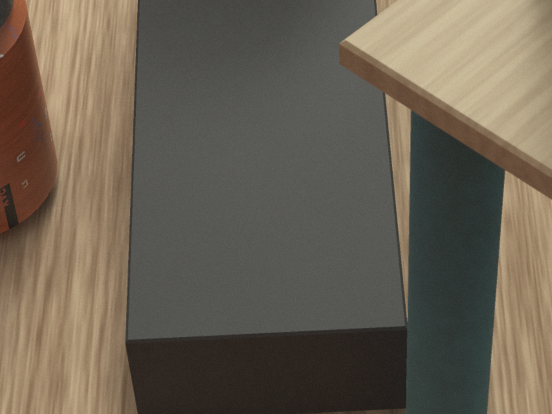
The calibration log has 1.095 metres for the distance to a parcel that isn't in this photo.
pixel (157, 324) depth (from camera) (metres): 0.504
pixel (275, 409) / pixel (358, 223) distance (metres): 0.06
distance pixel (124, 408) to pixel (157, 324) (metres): 0.042
